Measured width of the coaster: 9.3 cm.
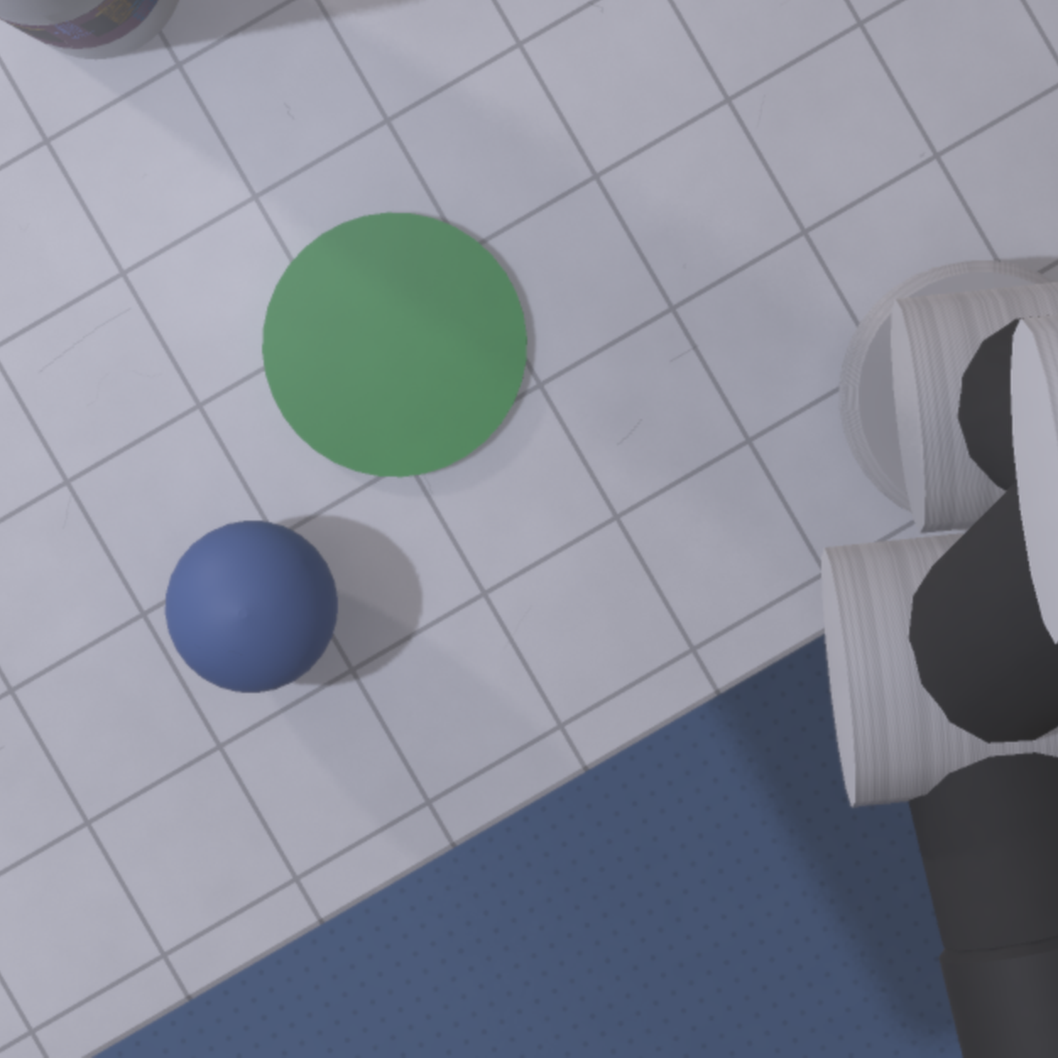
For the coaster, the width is 9.3 cm.
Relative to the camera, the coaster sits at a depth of 113.1 cm.
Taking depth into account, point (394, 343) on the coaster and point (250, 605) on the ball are 11.3 cm apart.
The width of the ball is 5.8 cm.
